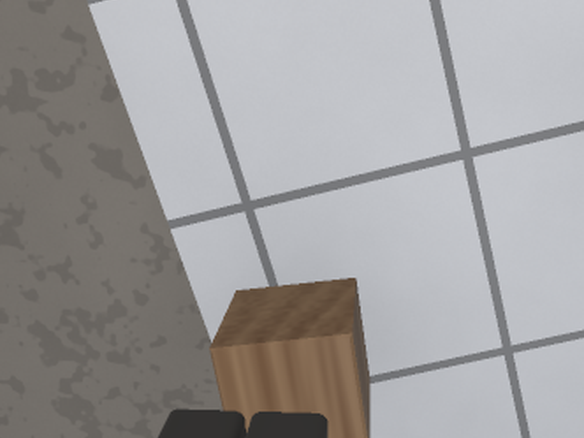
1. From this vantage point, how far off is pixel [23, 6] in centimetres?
17.6 cm
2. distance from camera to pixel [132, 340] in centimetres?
20.3 cm
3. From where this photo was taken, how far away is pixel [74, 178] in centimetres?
18.9 cm
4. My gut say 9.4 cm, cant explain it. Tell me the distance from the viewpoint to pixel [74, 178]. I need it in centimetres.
18.9 cm
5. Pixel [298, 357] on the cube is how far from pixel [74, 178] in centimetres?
7.9 cm
